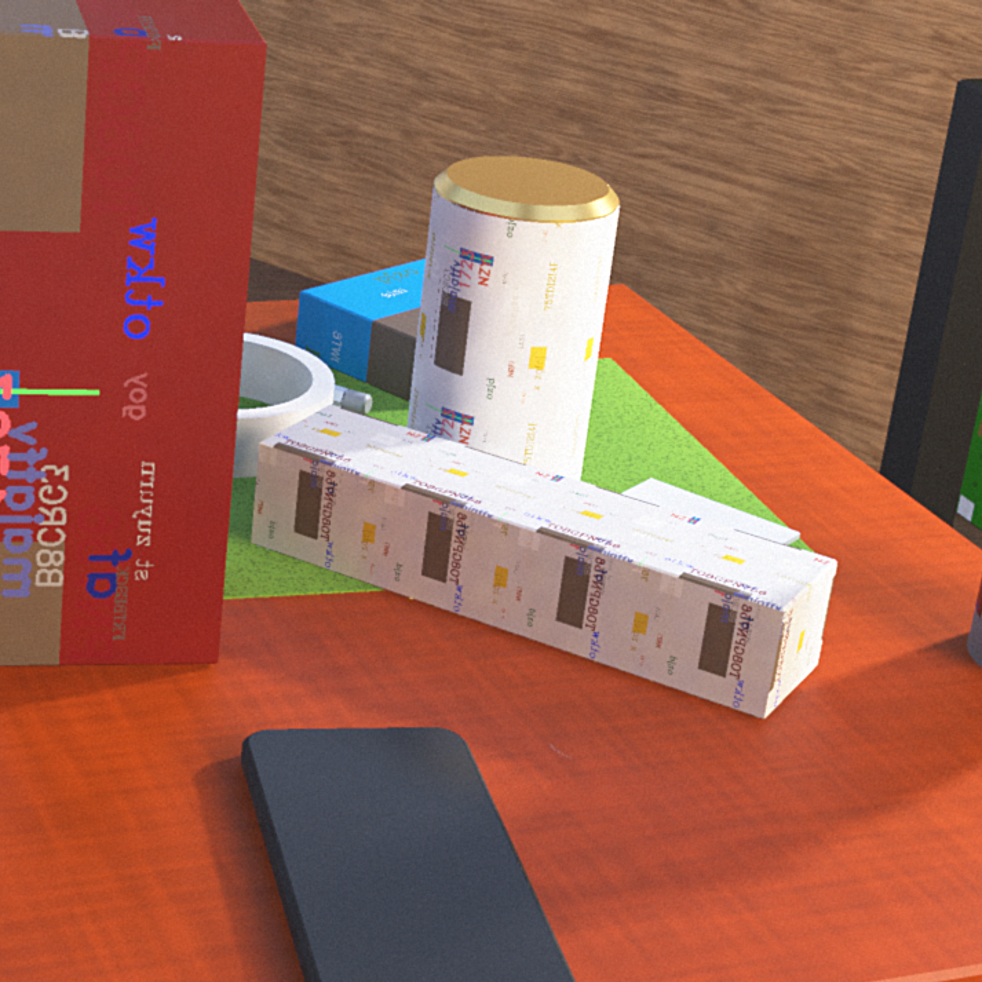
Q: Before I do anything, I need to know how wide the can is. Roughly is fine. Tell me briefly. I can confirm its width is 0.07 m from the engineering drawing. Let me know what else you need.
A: 0.07 m wide.
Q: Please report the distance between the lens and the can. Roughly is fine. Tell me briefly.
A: The camera is 0.93 m from the can.
